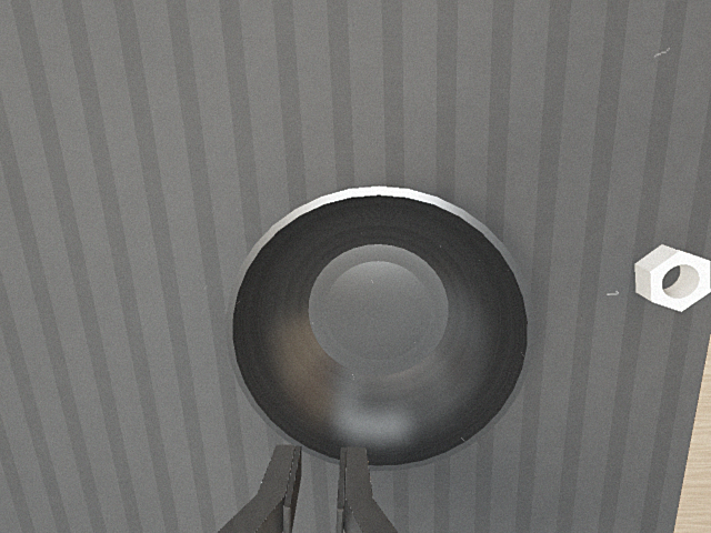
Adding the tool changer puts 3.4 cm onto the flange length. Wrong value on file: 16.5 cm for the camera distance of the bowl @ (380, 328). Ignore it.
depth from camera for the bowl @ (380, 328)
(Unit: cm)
approximately 23 cm

